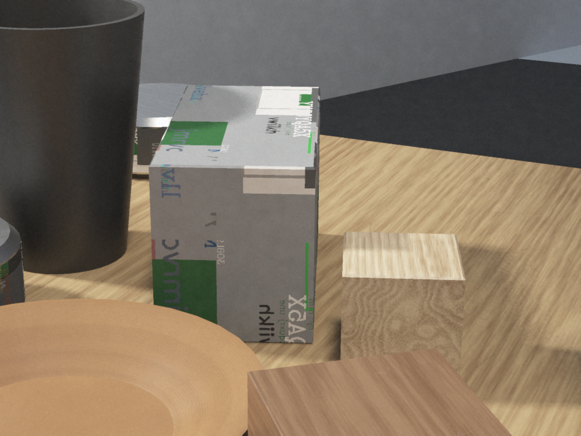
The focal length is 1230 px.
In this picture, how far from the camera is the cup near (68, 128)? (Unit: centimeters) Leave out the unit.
52.2
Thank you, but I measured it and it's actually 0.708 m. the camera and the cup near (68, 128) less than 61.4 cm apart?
No.
